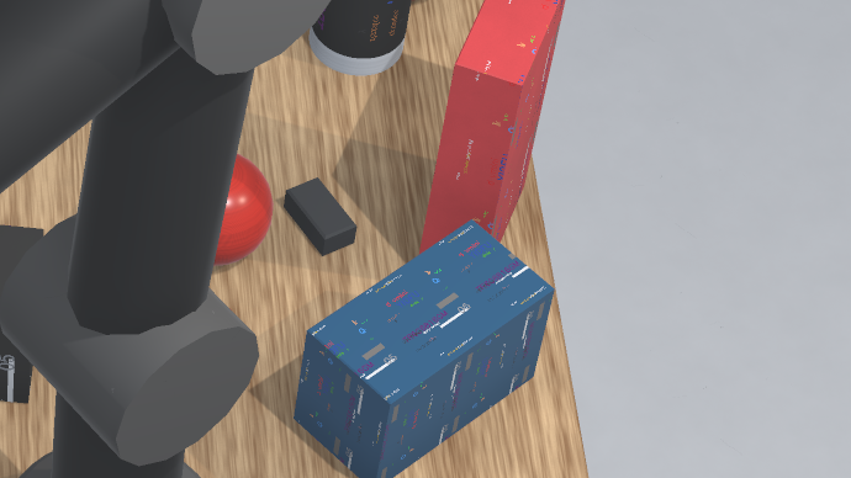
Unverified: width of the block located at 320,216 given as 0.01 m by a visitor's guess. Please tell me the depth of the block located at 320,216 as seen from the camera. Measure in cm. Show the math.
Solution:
Real size ≈ 2.5 cm
Opposite edges: (302, 231), (336, 203)
Size in the image = √((336 - 302)² + (231 - 203)²) = 44 px
Focal length ≈ 3280 px
Depth = focal length × real size / size in the image = 3280 × 2.5 / 44 = 186.4 cm
